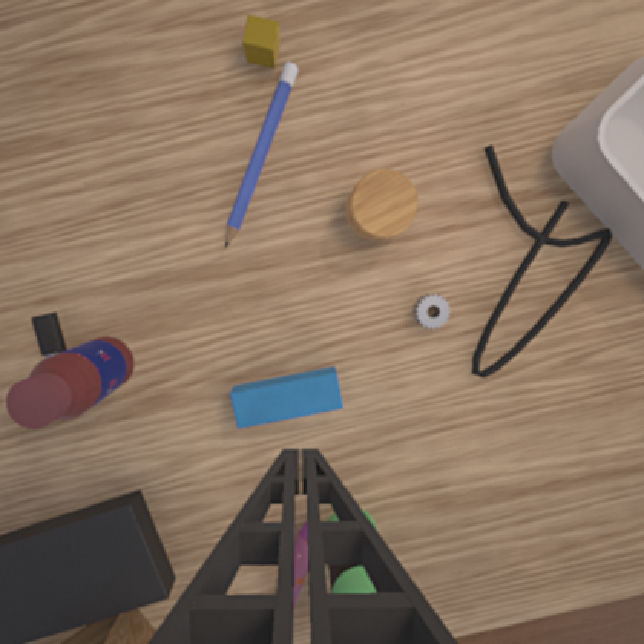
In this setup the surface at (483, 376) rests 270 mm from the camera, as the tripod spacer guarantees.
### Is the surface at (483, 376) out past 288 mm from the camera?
no

